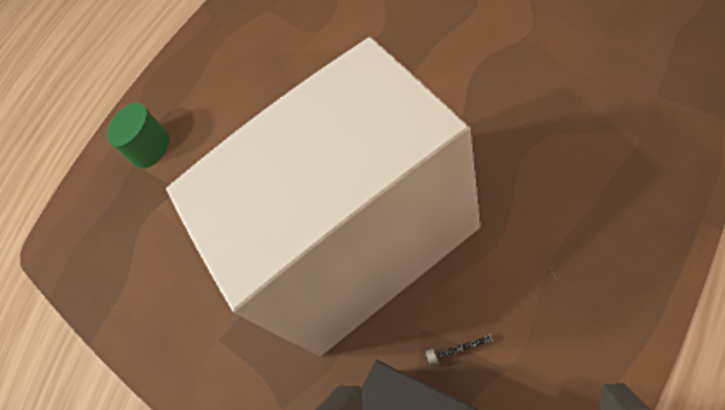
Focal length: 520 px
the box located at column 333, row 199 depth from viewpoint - 6.5 in
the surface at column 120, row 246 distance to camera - 11.4 in
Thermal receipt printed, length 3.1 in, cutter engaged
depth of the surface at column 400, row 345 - 8.8 in
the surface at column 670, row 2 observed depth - 10.7 in
